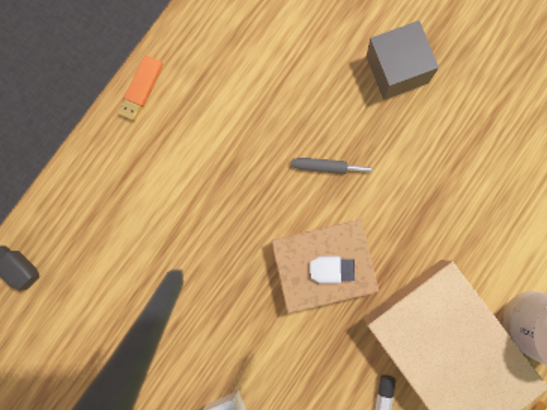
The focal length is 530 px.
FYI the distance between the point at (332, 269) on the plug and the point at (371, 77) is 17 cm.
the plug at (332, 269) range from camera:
40 cm
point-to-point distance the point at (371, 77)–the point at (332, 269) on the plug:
17 cm
